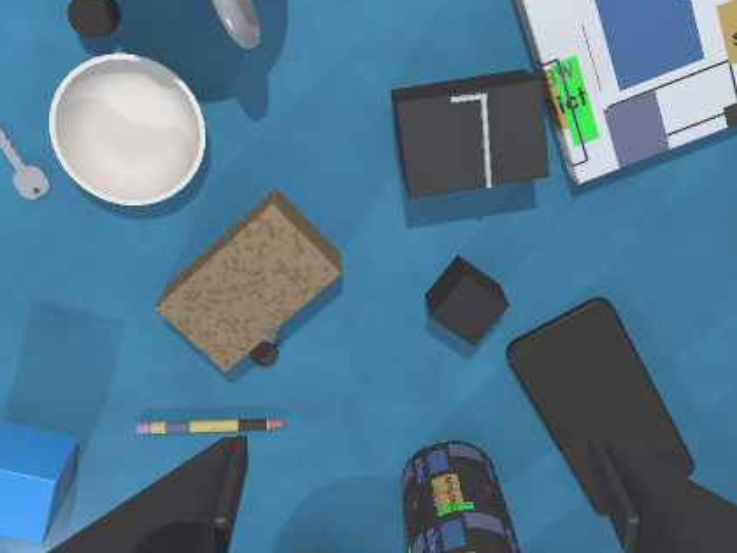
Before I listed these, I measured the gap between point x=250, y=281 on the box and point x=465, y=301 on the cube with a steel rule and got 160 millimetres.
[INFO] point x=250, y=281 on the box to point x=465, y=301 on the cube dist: 160 millimetres
